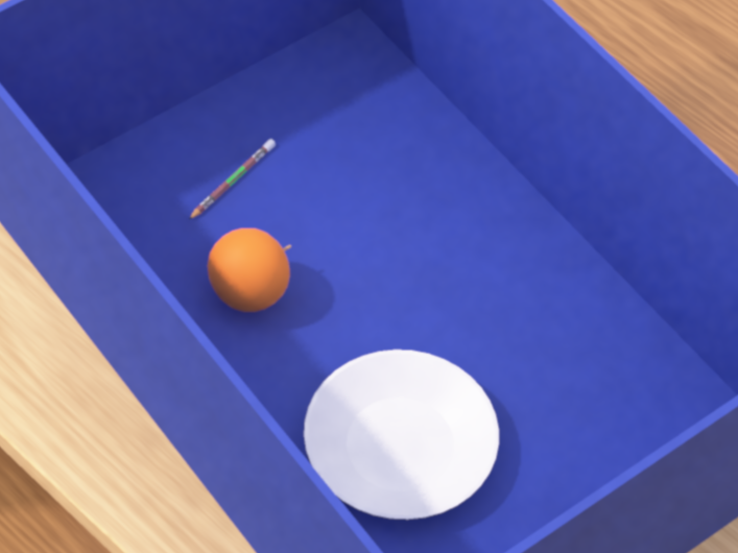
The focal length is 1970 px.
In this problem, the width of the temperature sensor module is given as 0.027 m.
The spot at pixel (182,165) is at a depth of 1.7 m.
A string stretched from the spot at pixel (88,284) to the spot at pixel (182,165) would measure 0.22 m.
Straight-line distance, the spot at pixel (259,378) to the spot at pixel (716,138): 1.36 m.
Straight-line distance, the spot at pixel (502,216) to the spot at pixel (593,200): 0.09 m.
